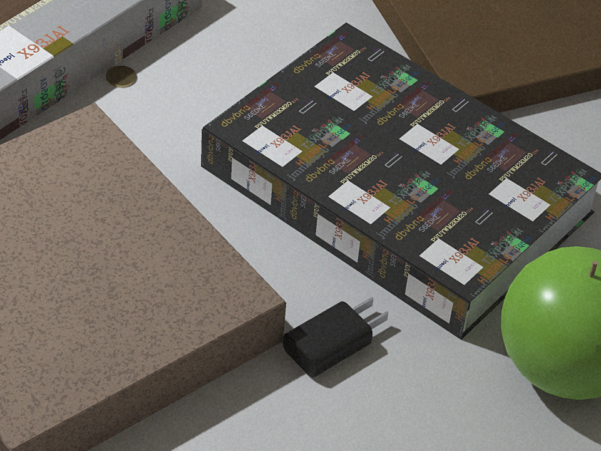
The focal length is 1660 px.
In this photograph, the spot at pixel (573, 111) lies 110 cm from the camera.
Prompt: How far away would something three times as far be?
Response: 330 cm

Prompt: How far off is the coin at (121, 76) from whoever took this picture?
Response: 109.3 cm

